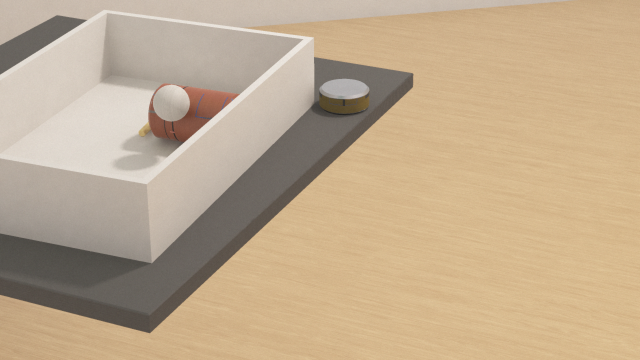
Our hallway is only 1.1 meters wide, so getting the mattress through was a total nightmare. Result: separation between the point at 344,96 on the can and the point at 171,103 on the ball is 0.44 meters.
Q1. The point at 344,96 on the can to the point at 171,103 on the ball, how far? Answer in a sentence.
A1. Going straight from the point at 344,96 on the can to the point at 171,103 on the ball covers 0.44 meters.

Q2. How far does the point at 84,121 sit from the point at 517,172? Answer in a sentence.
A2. Measured in 3D, the distance from the point at 517,172 to the point at 84,121 is 2.68 meters.

